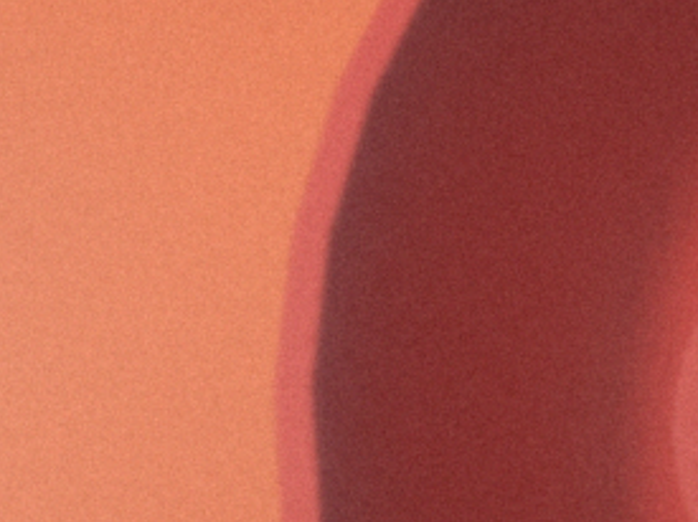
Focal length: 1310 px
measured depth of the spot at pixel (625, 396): 16.6 cm.
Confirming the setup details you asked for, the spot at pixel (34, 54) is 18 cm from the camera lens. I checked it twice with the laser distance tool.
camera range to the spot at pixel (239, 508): 16.7 cm.
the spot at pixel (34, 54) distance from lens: 18 cm.
